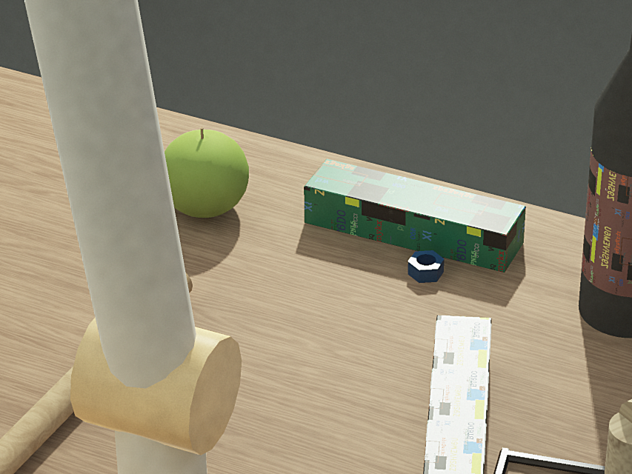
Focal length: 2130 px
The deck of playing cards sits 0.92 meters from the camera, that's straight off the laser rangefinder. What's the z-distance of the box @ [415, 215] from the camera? 1.75 meters
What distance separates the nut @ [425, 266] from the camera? 1.73 meters
